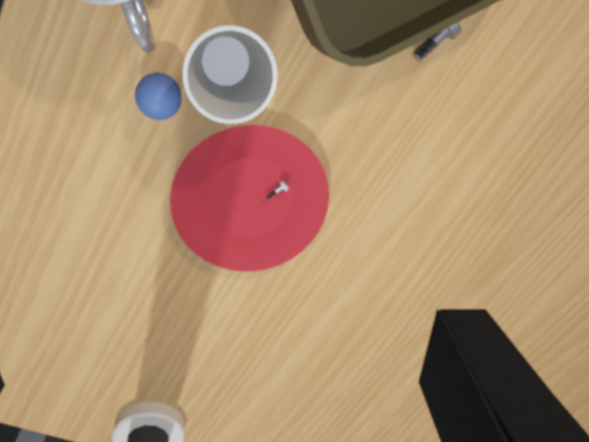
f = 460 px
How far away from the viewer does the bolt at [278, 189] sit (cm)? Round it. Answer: 45 cm
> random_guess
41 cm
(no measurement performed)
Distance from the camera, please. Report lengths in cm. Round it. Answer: 45 cm
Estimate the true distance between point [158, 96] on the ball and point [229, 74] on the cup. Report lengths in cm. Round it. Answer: 7 cm
